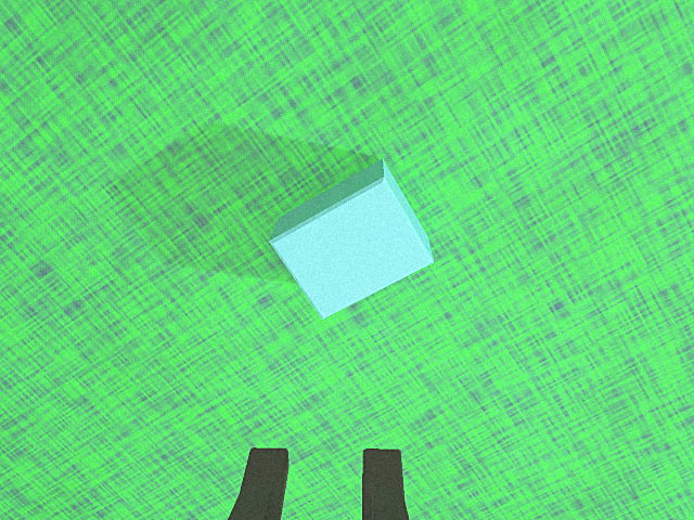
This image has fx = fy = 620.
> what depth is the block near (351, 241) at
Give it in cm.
25 centimeters.
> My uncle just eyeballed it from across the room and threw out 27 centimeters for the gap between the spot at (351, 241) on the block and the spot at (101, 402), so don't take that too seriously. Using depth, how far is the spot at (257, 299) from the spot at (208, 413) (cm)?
8 centimeters.
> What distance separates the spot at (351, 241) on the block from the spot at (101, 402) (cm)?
18 centimeters.
